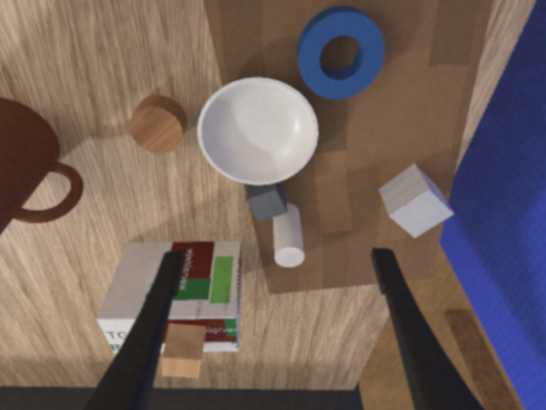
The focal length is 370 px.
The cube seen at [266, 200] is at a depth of 33.8 cm.
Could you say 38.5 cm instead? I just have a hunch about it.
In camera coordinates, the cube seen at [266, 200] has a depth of 33.8 cm.
